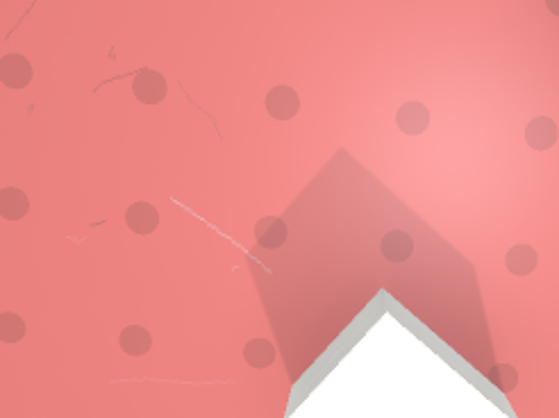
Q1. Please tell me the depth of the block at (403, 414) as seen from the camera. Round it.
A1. approximately 0.19m

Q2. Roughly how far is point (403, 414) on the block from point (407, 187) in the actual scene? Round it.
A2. approximately 0.07m

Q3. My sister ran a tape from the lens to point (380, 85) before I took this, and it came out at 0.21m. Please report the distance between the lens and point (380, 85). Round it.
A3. 0.21m

